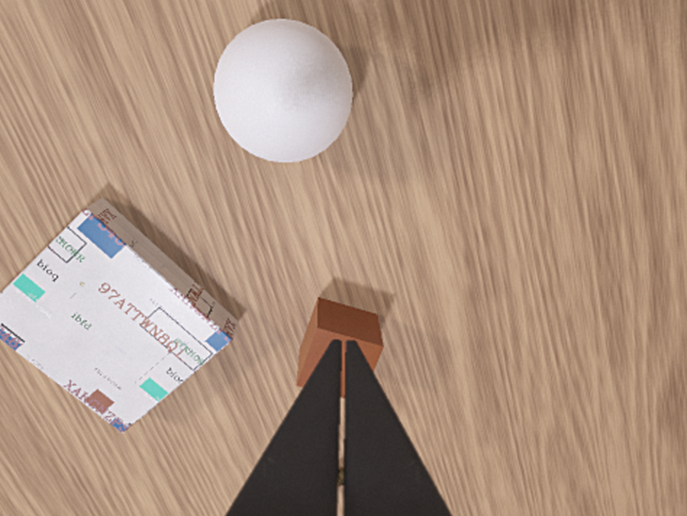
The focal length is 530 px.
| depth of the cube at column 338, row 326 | 30.6 centimeters. |
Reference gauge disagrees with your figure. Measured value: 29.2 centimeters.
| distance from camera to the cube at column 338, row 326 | 29.2 centimeters. |
